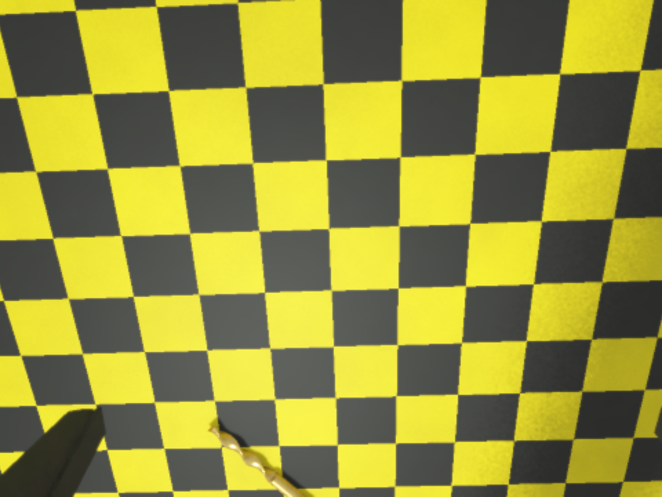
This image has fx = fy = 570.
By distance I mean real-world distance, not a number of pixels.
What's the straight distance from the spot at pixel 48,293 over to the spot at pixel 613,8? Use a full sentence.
A string stretched from the spot at pixel 48,293 to the spot at pixel 613,8 would measure 20.9cm.
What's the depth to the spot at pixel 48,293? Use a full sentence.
The camera is separated from the spot at pixel 48,293 by 20.5cm.
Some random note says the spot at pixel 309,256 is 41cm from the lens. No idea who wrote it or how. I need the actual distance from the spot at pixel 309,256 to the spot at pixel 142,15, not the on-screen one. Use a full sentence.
From the spot at pixel 309,256 to the spot at pixel 142,15 it is 9.3cm.
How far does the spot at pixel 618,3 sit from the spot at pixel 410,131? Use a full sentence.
A string stretched from the spot at pixel 410,131 to the spot at pixel 618,3 would measure 6.9cm.
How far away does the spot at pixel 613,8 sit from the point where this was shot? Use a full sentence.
The depth of the spot at pixel 613,8 is 16.8cm.
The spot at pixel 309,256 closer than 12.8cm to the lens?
nope
